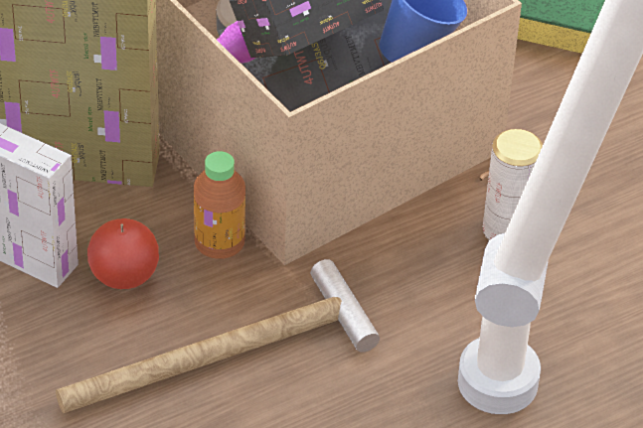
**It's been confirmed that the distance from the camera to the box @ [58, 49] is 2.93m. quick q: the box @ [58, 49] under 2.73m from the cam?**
No

